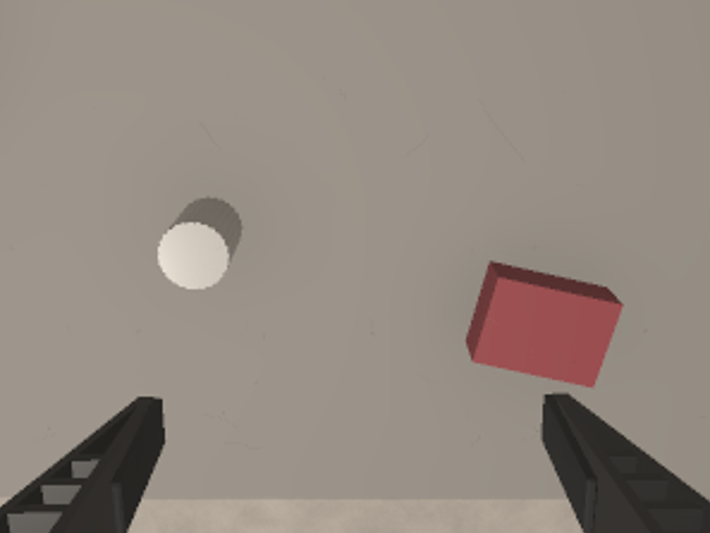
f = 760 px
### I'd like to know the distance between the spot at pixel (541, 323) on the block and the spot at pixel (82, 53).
approximately 7.2 in

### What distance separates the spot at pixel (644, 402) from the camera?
approximately 11.8 in

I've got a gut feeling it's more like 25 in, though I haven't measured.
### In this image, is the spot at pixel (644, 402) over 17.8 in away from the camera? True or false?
false

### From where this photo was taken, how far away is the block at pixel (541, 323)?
approximately 10.6 in

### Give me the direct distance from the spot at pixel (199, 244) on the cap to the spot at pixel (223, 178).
approximately 1.4 in

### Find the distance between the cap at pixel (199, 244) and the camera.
approximately 9.5 in

